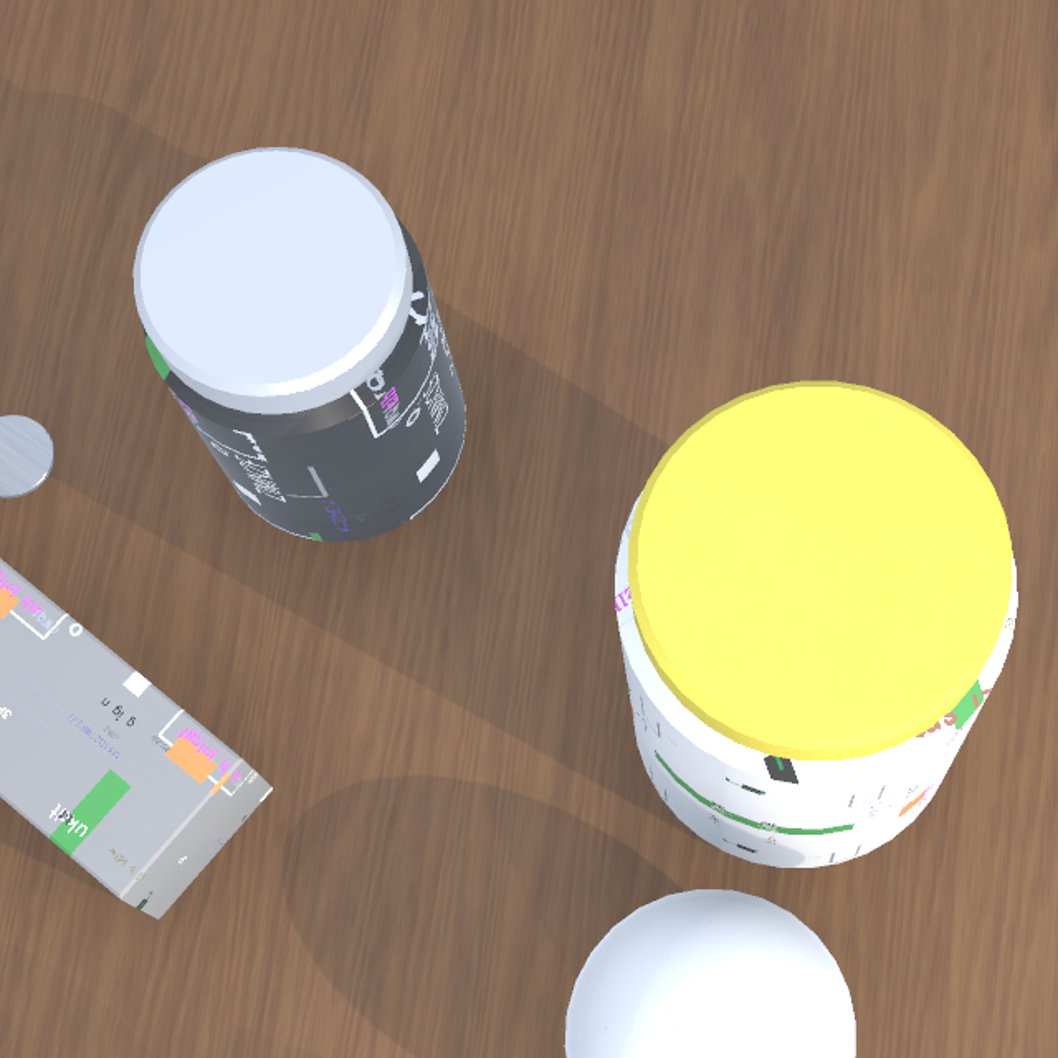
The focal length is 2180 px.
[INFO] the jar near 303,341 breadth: 6.3 cm.
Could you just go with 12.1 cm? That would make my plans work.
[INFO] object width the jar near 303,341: 6.3 cm.
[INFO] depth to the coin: 57.3 cm.
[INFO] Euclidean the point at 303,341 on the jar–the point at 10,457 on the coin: 14.2 cm.
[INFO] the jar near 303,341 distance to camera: 47.1 cm.
